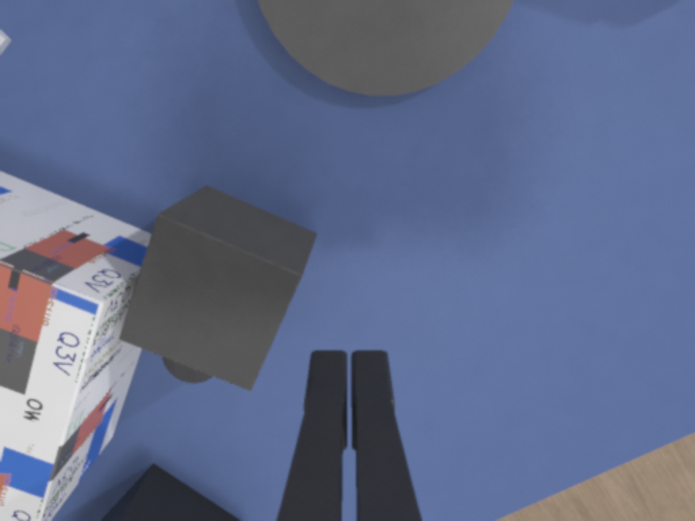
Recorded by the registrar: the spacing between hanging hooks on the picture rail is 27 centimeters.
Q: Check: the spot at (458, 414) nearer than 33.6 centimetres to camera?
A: yes
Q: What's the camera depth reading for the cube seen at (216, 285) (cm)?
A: 15.1 centimetres
